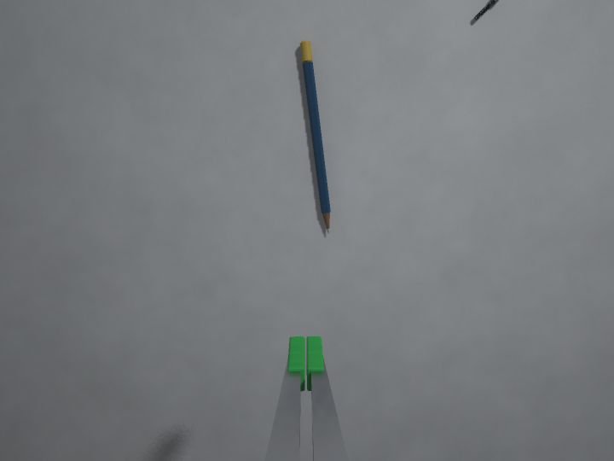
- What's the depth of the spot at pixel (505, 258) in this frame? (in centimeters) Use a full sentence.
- The spot at pixel (505, 258) is at a depth of 29 cm.
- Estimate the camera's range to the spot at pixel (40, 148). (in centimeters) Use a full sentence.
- The depth of the spot at pixel (40, 148) is 27 cm.
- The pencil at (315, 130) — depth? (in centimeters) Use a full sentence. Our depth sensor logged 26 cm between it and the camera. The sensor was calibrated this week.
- The camera is separated from the pencil at (315, 130) by 26 cm.
